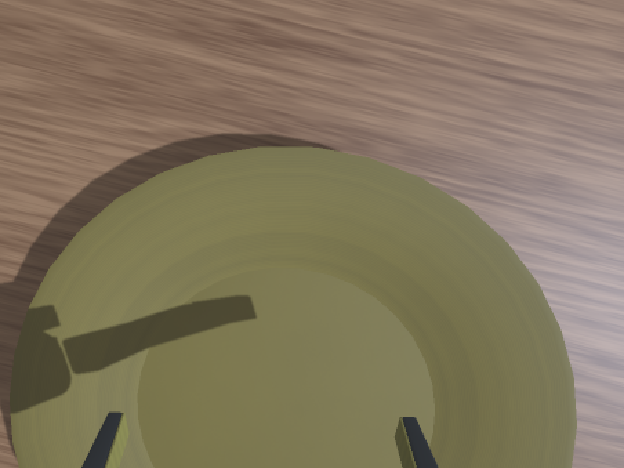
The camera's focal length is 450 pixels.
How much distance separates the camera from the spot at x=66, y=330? 6.8 inches
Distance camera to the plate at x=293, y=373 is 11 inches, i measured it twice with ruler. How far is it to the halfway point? 5.5 inches
